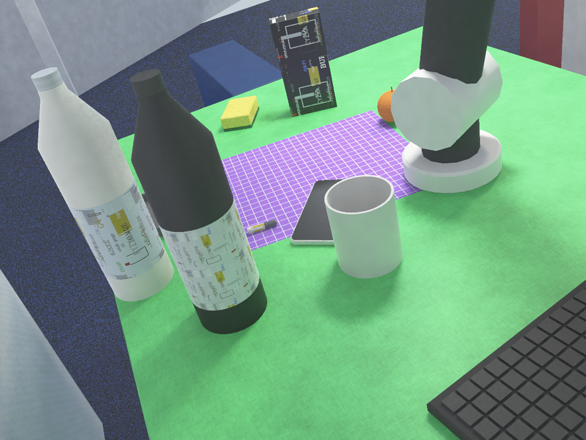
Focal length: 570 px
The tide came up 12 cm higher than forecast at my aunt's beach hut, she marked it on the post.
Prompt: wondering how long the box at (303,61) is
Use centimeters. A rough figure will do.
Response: 19 cm, roughly.

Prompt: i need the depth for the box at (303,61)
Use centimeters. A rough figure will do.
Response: 109 cm or so.

